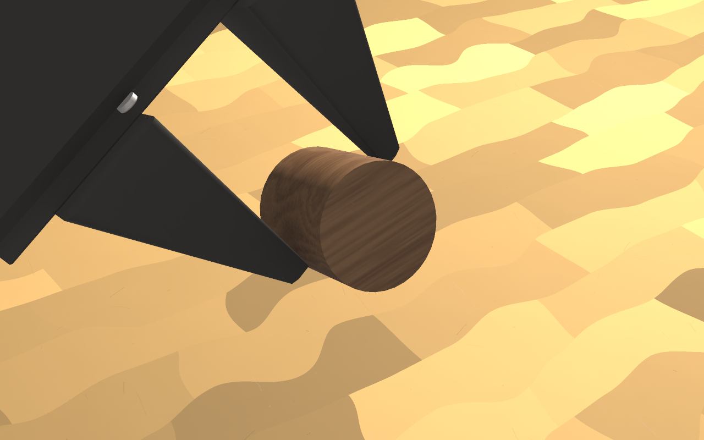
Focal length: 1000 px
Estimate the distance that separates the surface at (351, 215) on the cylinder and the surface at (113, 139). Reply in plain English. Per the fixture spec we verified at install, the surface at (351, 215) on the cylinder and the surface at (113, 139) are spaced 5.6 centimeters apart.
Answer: 5.6 centimeters, as you mentioned.
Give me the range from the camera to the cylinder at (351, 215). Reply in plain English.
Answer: 23.1 centimeters.
